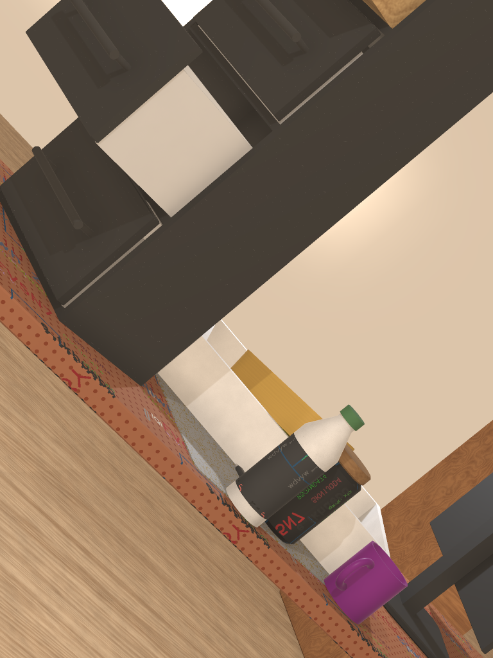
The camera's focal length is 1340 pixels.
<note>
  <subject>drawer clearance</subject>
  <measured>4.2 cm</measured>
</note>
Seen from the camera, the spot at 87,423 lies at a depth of 373 cm.
